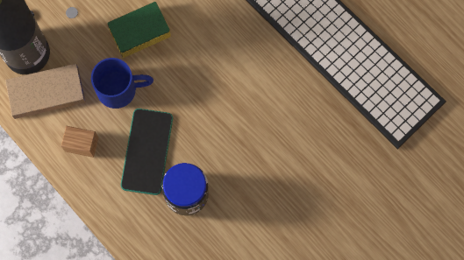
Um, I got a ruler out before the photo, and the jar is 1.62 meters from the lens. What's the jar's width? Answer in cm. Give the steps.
Depth ≈ 162.0 cm (from the question)
Edges: (161, 189), (208, 189)
Apparent size = 208 − 161 = 47 px
Focal length ≈ 960 px
Actual size = depth × apparent size / focal length = 162.0 × 47 / 960 = 7.9 cm
